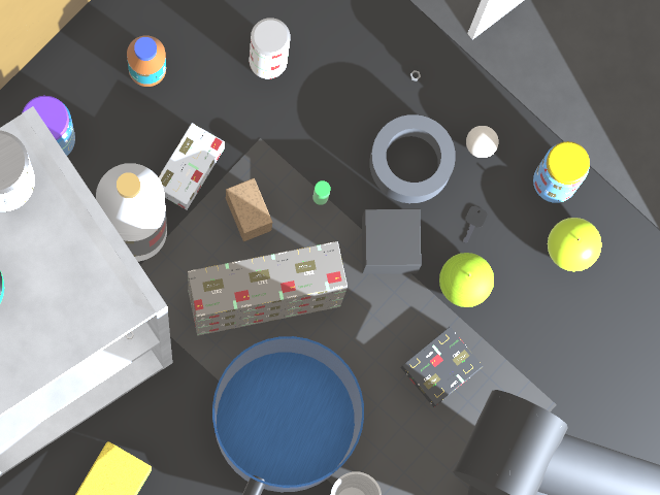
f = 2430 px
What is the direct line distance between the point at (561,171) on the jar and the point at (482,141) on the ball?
Around 0.14 m.
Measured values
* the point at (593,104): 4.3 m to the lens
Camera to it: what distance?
Depth: 4.3 m.
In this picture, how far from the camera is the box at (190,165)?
3.36 m from the camera.
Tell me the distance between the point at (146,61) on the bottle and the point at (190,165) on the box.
Straight line: 0.16 m.
